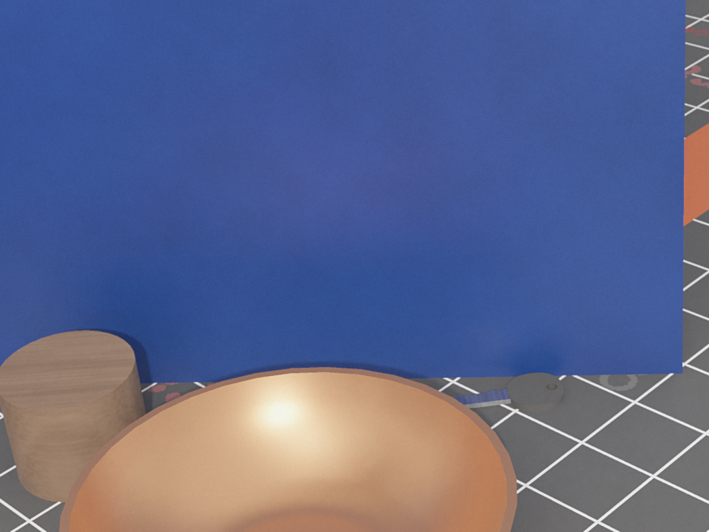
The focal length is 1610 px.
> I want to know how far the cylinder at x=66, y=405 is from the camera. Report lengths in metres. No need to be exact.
I'd say 0.53 meters.
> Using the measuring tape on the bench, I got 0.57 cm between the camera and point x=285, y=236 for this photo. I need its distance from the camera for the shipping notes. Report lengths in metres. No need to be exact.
That 0.57 cm doesn't fit this picture. I'd estimate 0.57 meters.
